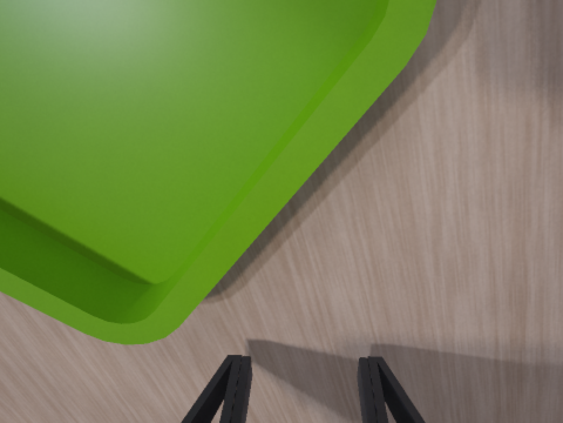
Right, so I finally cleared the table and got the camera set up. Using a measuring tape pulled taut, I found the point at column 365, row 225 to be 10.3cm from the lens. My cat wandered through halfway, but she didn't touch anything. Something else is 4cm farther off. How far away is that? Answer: 14.3cm.
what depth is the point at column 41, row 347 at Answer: 13.8cm.
